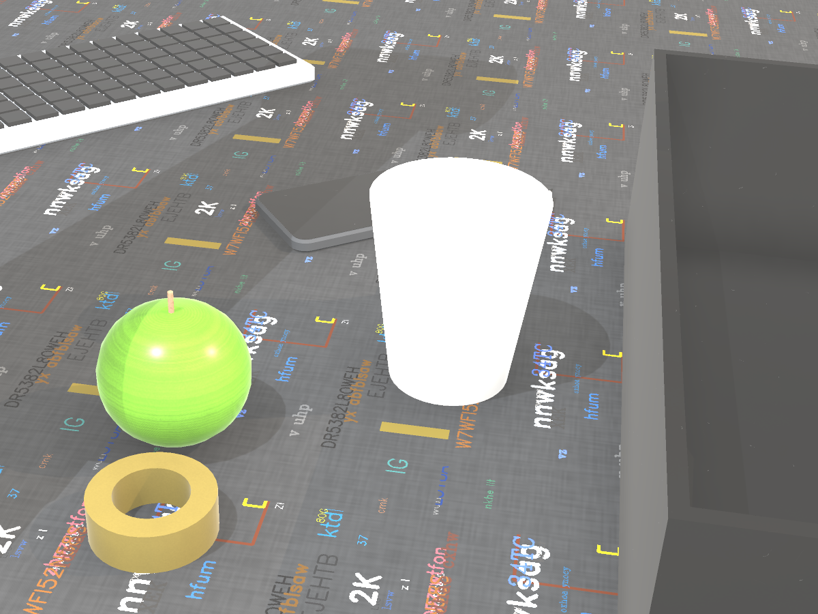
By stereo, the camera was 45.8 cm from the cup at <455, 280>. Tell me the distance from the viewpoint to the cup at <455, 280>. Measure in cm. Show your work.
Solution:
Distance from the camera ~ 45.8 cm (as stated)
No estimate is needed, so the answer is 45.8 cm.
